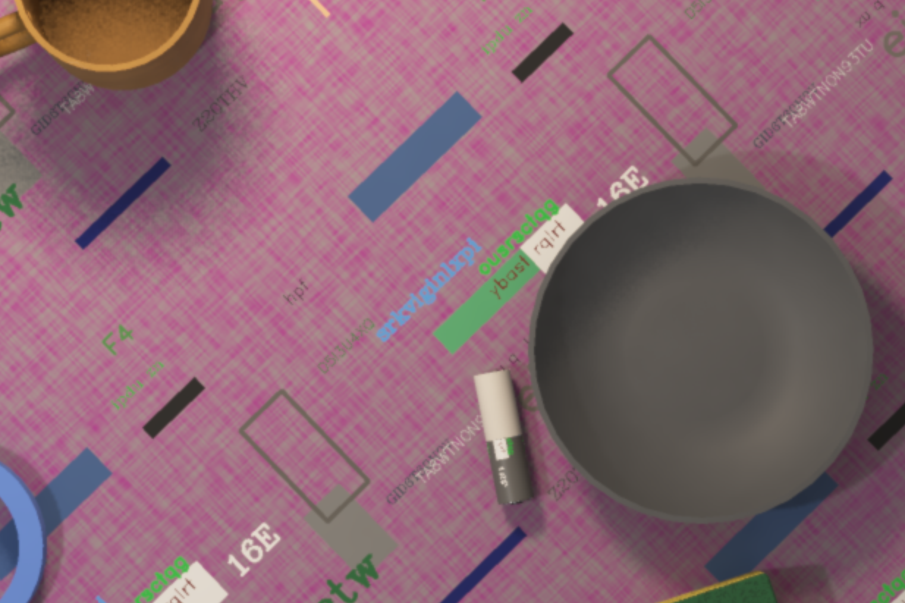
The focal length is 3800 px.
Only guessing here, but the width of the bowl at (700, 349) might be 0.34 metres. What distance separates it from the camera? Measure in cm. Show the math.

Real size ≈ 16.9 cm
Edge pixels: (528, 350), (871, 350)
Size in the image = 871 − 528 = 343 px
Depth = focal length × real size ÷ size in the image = 3800 × 16.9 ÷ 343 = 187.2 cm
